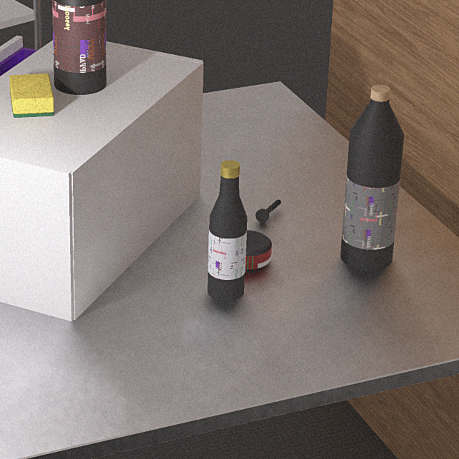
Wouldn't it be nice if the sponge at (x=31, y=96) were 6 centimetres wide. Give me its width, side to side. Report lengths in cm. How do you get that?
Distance from the camera ≈ 254.1 cm
Opposite edges: (11, 96), (52, 94)
Size in pixels = √((52 - 11)² + (96 - 94)²) = 41 px
Focal length ≈ 1590 px
True size = distance from the camera · size in pixels / focal length = 254.1 · 41 / 1590 = 6.6 cm
